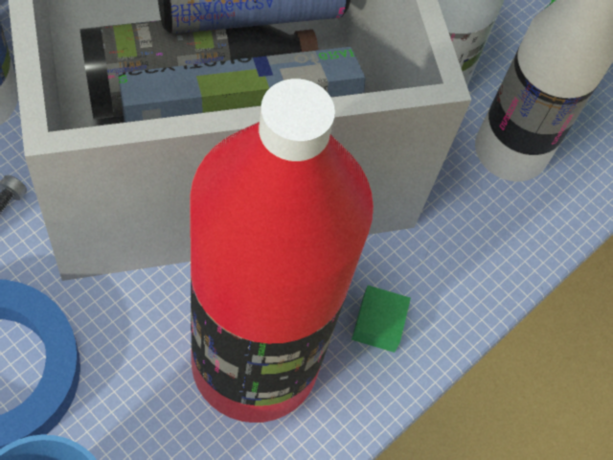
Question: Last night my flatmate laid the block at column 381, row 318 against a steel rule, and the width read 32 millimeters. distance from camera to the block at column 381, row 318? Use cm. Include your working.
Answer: Actual size ≈ 3.2 cm (as stated)
Endpoints: (358, 312), (403, 325)
Apparent size = sqrt((403 - 358)^2 + (325 - 312)^2) = 47 px
Focal length ≈ 970 px
Distance from the camera = focal length * actual size / apparent size = 970 * 3.2 / 47 = 66.0 cm
